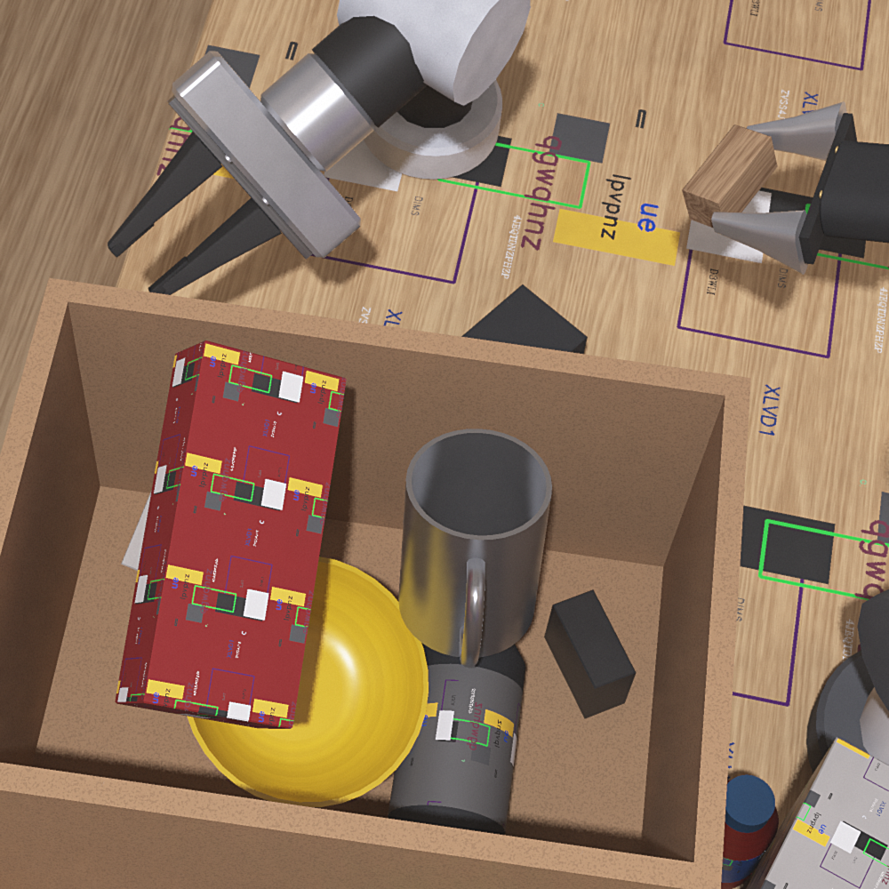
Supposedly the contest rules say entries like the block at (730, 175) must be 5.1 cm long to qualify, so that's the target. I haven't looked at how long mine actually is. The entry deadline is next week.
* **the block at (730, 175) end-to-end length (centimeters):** 6.4
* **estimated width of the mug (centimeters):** 7.8
